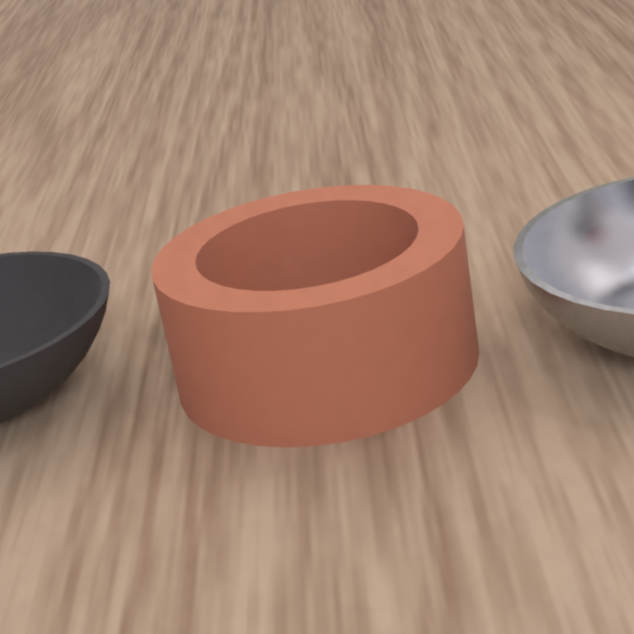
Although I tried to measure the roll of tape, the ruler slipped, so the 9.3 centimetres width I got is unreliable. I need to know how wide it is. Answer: Approx. 10.2 centimetres.
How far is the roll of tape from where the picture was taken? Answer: Approx. 41.8 centimetres.
